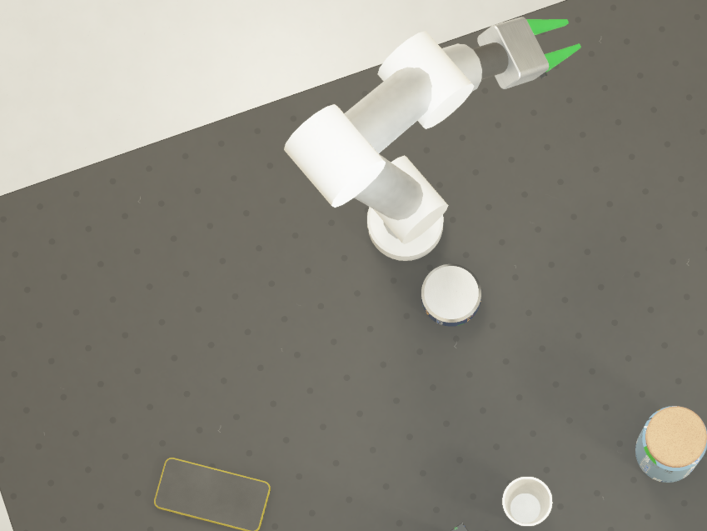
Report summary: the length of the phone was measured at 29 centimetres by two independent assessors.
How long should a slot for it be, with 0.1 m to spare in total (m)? 0.39 m.
